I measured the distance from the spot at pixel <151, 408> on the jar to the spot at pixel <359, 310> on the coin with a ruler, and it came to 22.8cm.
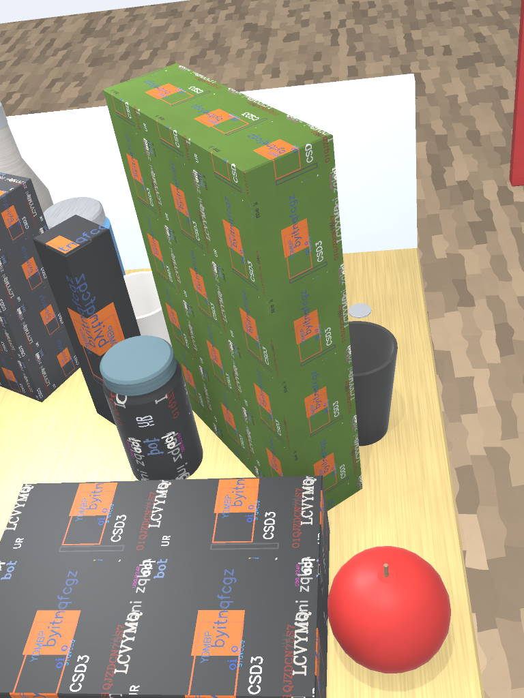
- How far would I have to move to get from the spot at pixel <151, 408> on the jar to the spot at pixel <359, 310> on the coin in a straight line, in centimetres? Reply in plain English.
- That's given as 22.8cm.
